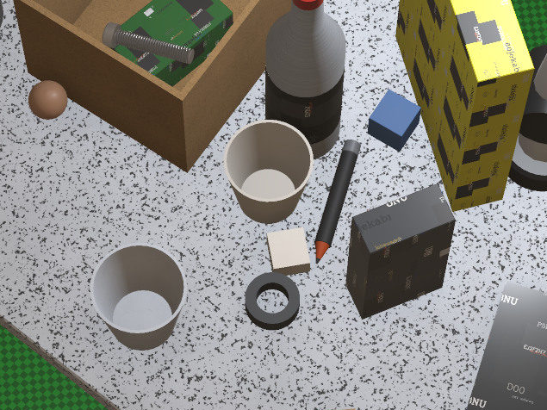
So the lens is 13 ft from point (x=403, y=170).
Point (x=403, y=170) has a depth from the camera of 13 ft.
